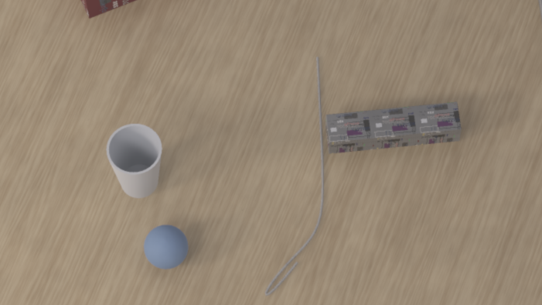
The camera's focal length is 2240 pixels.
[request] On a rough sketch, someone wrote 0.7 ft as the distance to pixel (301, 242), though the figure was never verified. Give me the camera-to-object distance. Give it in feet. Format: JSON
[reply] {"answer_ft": 9.5}
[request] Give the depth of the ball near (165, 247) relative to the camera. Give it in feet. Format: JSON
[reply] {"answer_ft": 9.3}
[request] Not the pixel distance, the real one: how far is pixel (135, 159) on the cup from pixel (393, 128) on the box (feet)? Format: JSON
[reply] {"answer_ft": 1.1}
